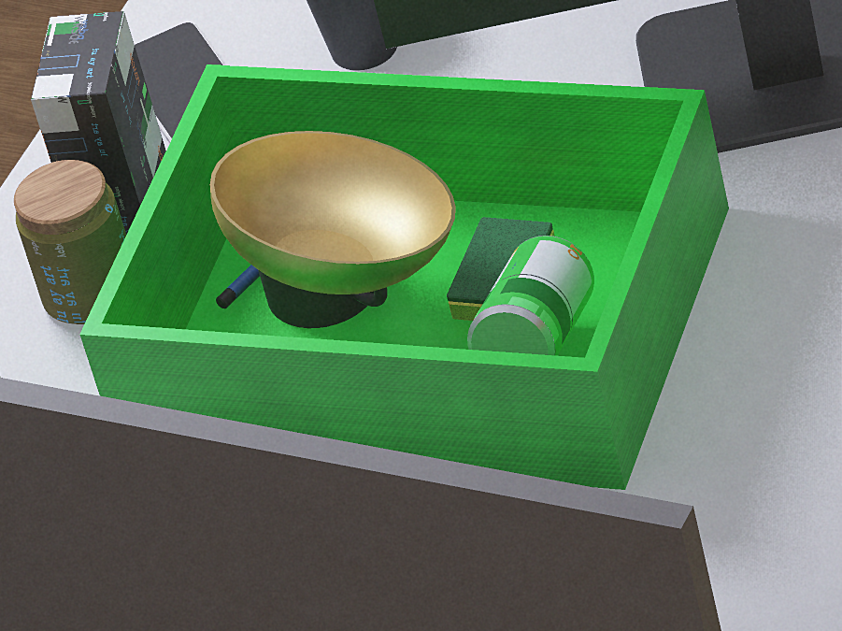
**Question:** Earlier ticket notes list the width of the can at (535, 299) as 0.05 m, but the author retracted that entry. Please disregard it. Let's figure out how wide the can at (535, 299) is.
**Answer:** 0.06 m

